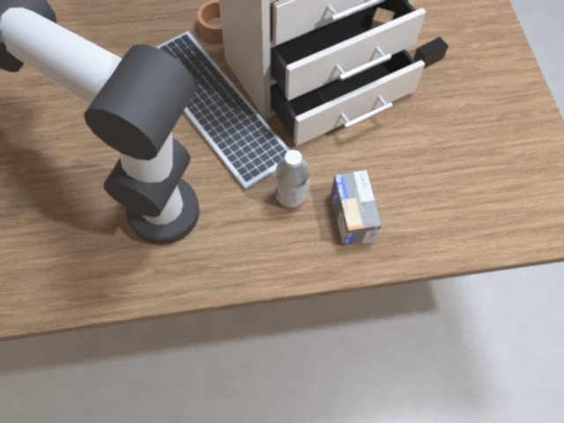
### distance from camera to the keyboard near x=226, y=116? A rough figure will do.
Relative to the camera, the keyboard near x=226, y=116 sits at a depth of 120cm.

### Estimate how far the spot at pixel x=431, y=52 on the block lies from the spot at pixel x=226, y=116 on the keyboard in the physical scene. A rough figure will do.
As the crow flies, the spot at pixel x=226, y=116 on the keyboard to the spot at pixel x=431, y=52 on the block is 49cm.

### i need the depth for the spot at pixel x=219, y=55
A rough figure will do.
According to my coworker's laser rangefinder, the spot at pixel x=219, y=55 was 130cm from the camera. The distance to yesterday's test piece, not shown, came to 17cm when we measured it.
Measured from the camera, the spot at pixel x=219, y=55 is 130cm away.

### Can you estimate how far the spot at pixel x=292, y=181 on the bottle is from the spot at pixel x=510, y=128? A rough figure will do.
As the crow flies, the spot at pixel x=292, y=181 on the bottle to the spot at pixel x=510, y=128 is 54cm.

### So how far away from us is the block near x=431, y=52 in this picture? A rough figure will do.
The block near x=431, y=52 has a depth from the camera of 125cm.

